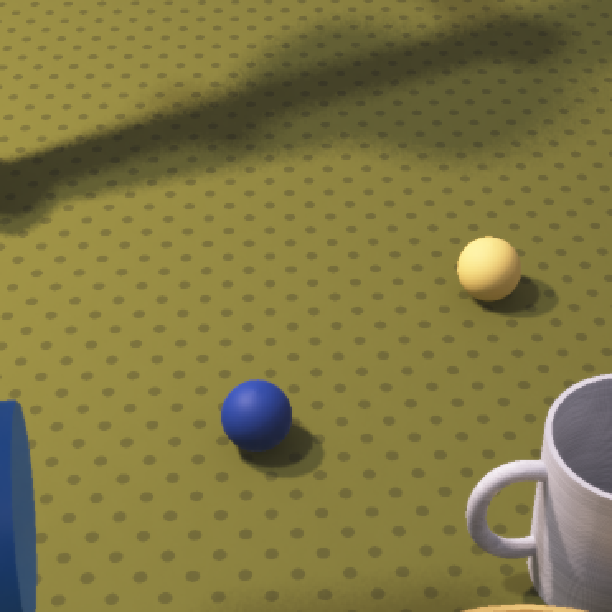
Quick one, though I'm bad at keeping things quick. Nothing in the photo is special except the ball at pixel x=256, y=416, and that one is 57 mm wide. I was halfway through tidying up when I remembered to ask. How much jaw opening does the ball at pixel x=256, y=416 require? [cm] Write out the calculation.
Actual span = 5.7 cm, as given
No estimate is needed, so the answer is 5.7 cm.
